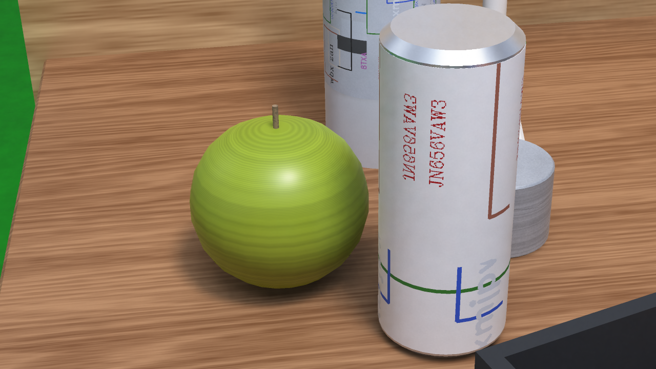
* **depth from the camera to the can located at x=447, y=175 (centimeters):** 41
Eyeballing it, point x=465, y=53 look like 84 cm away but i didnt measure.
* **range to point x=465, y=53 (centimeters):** 39
